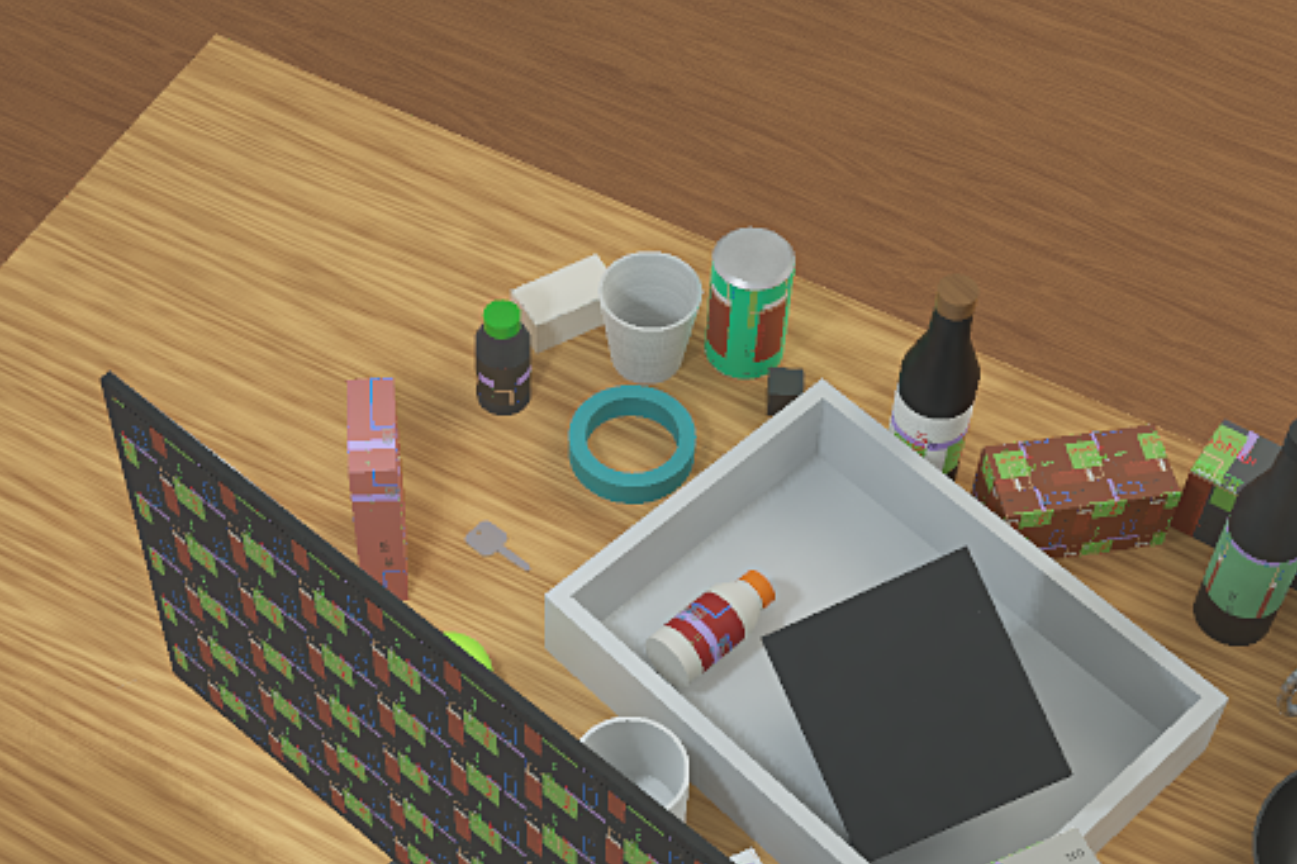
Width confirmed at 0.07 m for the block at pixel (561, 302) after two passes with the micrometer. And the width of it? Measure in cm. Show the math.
Actual span = 7.0 cm, as given
No estimate is needed, so the answer is 7.0 cm.
